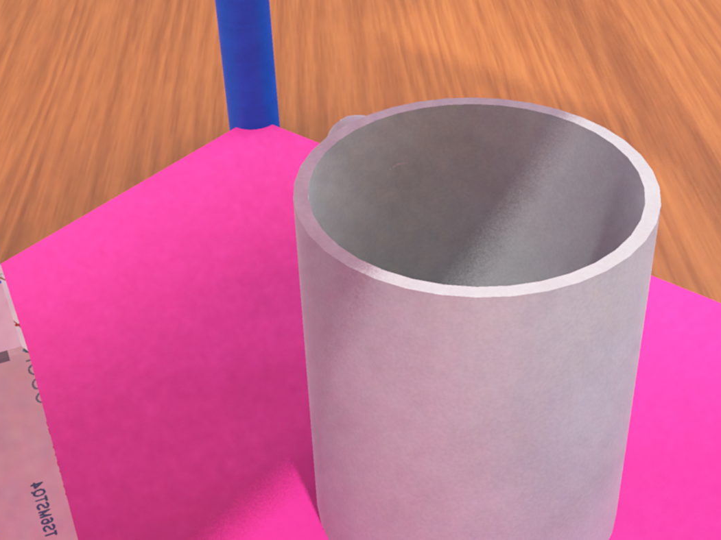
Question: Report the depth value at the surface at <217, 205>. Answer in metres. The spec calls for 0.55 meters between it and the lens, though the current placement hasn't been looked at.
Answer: 0.394 meters

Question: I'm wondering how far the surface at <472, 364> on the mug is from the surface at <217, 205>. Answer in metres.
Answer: 0.195 meters

